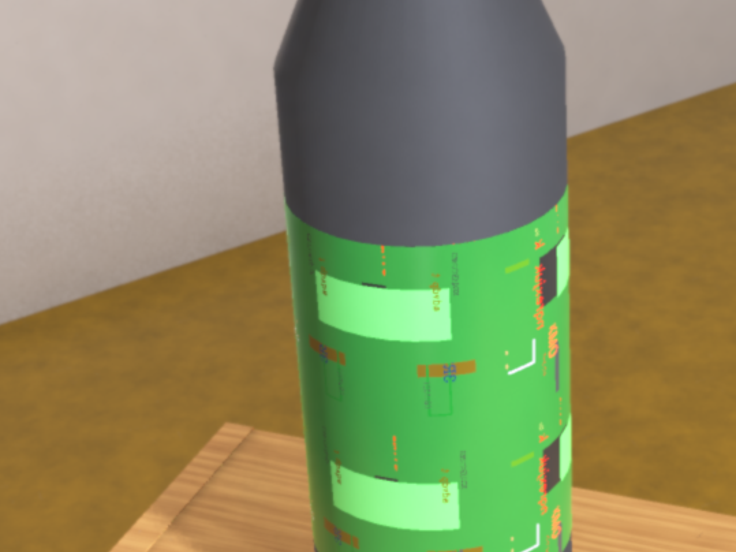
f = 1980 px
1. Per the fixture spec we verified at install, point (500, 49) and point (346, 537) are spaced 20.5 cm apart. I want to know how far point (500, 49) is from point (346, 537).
20.5 cm
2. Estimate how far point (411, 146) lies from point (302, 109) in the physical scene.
4.3 cm
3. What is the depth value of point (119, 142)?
523.3 cm
